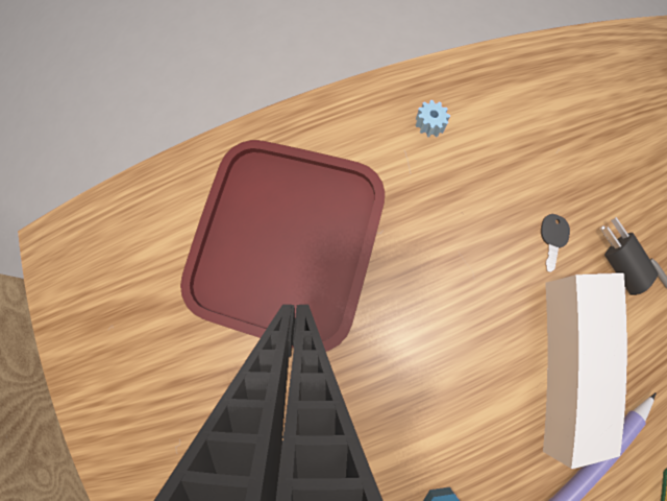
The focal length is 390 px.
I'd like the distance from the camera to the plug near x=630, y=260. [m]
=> 0.231
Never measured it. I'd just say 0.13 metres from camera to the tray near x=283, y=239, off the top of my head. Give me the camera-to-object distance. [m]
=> 0.264
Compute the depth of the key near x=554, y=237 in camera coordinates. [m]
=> 0.258
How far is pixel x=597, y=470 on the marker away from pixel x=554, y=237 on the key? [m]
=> 0.181
